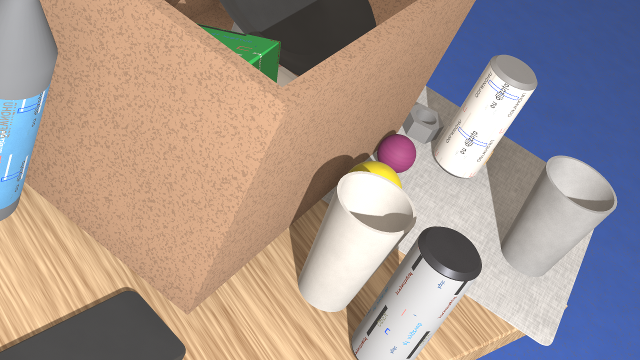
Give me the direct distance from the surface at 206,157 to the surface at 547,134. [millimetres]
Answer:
Approx. 1935 mm.
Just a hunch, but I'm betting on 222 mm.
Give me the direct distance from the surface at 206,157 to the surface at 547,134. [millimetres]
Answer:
Approx. 1935 mm.
